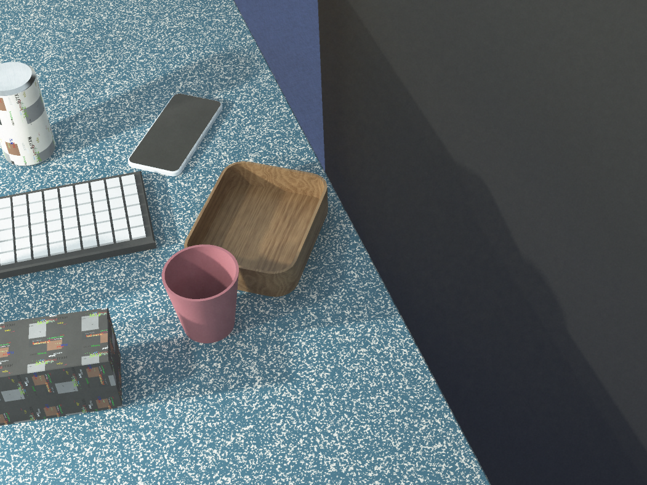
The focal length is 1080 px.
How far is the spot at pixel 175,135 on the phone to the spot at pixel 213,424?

45.8 centimeters

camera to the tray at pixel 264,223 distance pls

130.5 centimeters

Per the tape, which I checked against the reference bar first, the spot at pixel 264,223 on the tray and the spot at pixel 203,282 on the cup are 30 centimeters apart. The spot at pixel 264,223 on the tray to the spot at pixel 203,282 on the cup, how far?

30 centimeters

